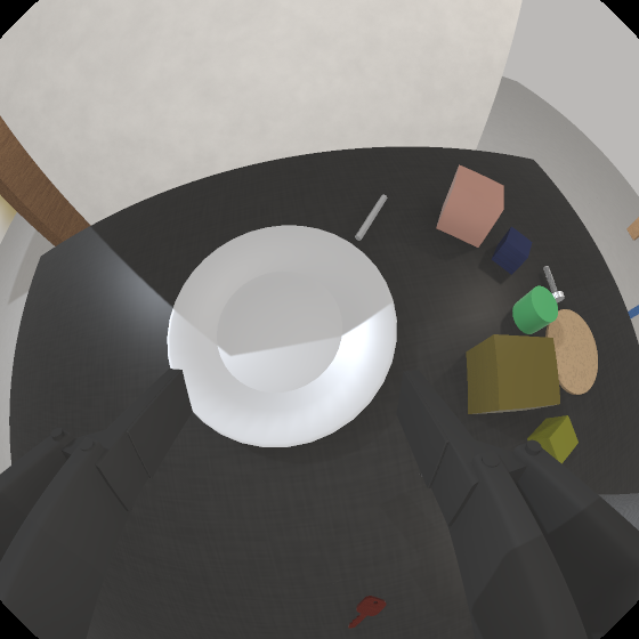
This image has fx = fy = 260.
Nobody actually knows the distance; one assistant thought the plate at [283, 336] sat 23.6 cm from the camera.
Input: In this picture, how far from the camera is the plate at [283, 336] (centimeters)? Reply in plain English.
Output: It's 21.4 cm away.
